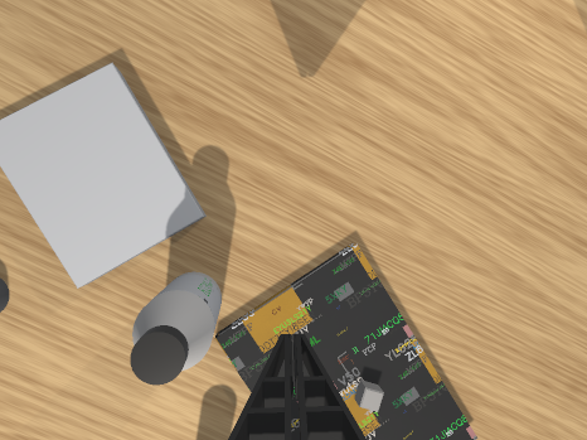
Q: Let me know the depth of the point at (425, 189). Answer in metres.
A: 0.389
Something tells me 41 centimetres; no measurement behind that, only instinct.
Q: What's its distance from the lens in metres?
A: 0.389
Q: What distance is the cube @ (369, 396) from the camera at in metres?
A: 0.347
